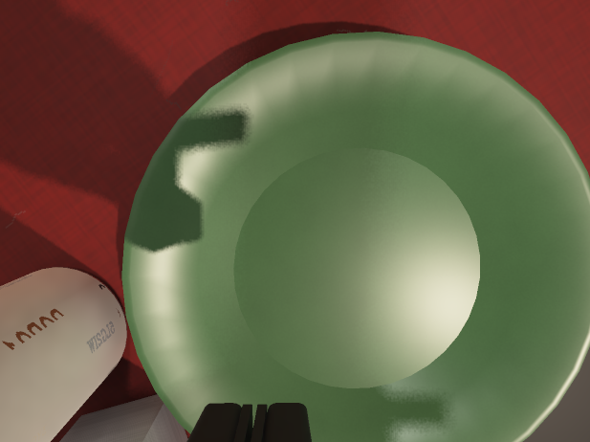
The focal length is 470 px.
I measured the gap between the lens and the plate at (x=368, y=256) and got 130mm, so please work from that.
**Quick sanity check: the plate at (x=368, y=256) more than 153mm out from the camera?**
No

